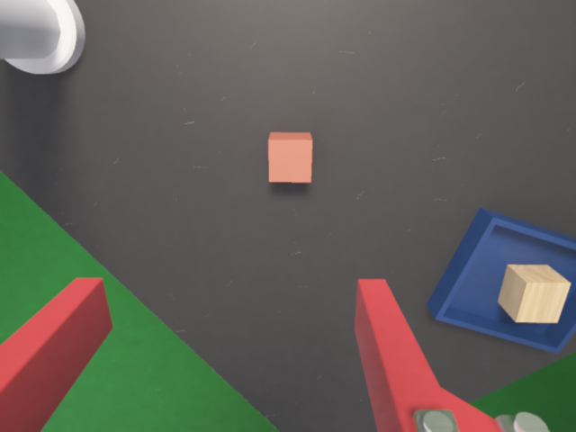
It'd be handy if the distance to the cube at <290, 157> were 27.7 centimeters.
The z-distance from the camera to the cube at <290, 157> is 38.2 centimeters.
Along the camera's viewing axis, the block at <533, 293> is 44 centimeters out.
